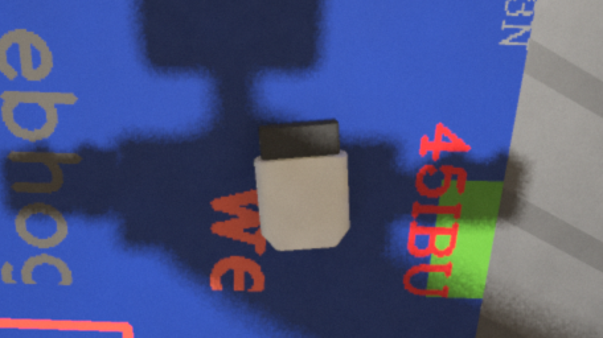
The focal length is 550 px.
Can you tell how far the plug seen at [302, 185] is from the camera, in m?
0.18 meters

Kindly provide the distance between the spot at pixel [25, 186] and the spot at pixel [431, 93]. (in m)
0.14 meters

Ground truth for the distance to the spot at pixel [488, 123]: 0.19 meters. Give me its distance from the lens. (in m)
0.19 meters

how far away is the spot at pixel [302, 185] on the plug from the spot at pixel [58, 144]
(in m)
0.09 meters

